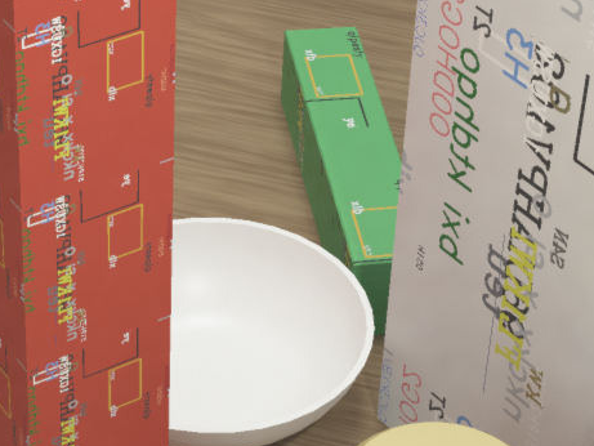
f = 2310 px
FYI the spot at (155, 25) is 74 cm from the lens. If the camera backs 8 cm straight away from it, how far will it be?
82 cm.

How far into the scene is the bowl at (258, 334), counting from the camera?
Approx. 101.1 cm.

